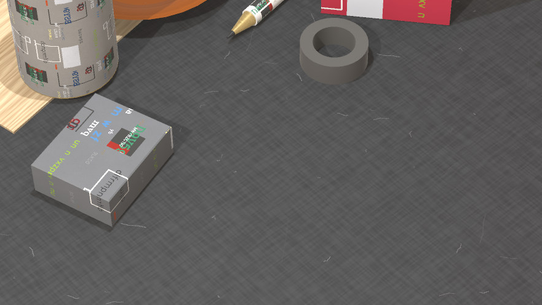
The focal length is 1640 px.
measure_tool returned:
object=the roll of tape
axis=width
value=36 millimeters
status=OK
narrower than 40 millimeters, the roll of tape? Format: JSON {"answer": true}
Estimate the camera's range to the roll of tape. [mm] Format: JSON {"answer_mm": 866}
